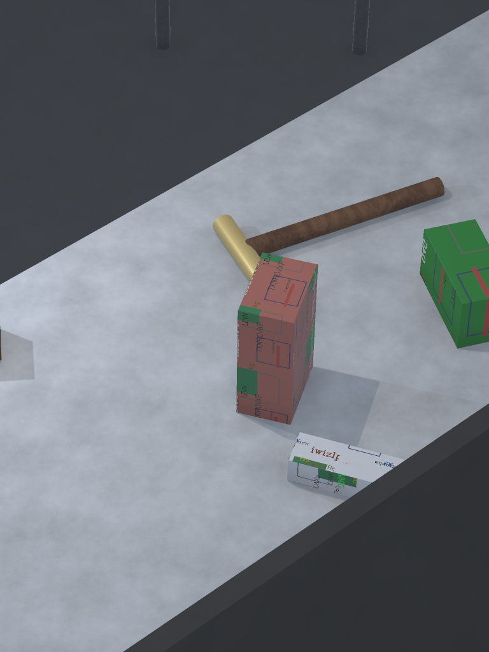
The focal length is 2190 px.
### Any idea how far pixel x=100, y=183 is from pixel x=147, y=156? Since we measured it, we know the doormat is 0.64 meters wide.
about 0.11 meters

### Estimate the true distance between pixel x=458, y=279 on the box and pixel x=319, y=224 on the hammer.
about 0.22 meters

